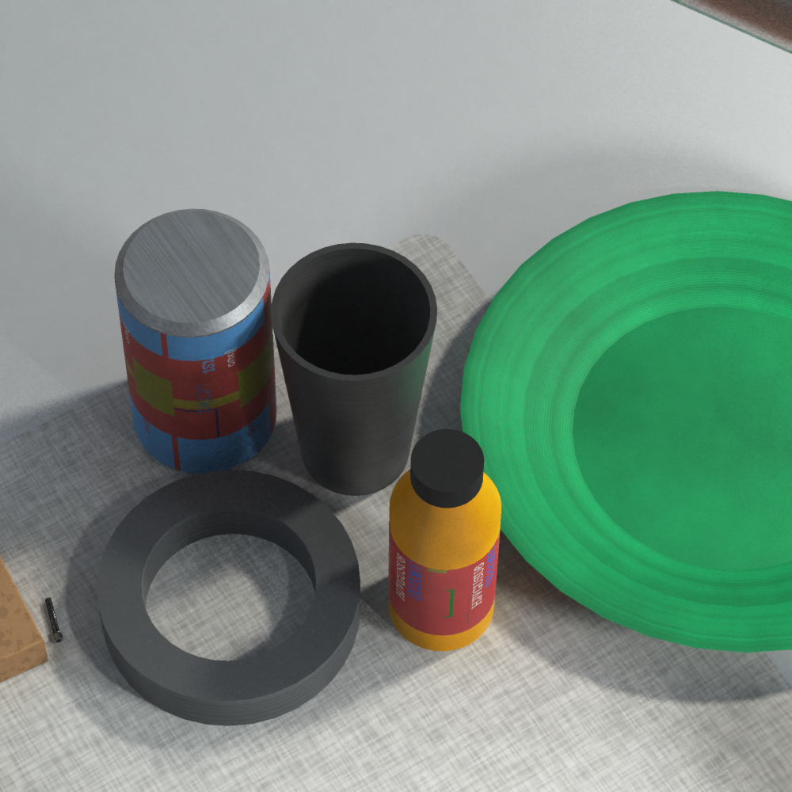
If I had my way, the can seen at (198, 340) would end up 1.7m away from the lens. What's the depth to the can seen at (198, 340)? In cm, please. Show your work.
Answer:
Actual size ~ 6.5 cm
Edges: (124, 350), (272, 331)
Size in pixels = sqrt((272 - 124)**2 + (350 - 331)**2) = 149 px
Focal length ~ 2940 px
Depth = focal length * actual size / size in pixels = 2940 * 6.5 / 149 = 128.3 cm
